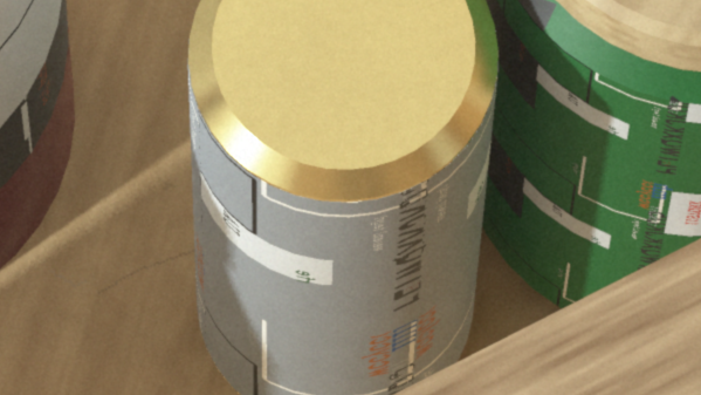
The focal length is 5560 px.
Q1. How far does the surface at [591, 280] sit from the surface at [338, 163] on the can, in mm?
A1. 117 millimeters

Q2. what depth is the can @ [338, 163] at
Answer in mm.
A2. 939 millimeters

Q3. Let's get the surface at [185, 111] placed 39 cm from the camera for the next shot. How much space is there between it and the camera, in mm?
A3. 1086 millimeters

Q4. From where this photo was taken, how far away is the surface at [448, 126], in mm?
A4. 942 millimeters

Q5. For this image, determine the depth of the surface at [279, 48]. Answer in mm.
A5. 946 millimeters

